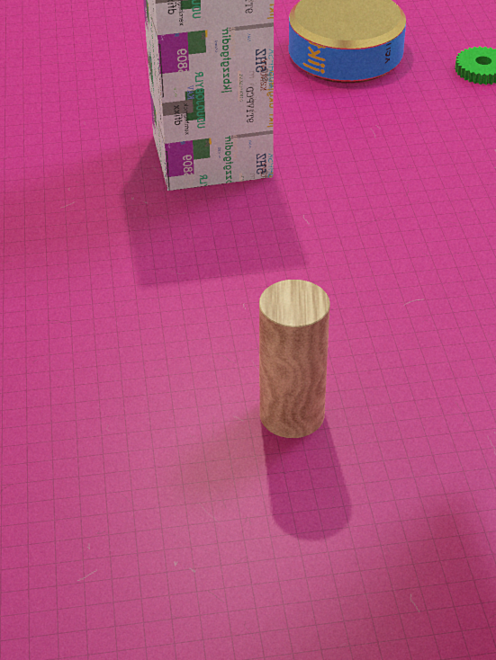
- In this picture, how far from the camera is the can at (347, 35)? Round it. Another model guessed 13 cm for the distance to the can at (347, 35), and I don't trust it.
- 86 cm
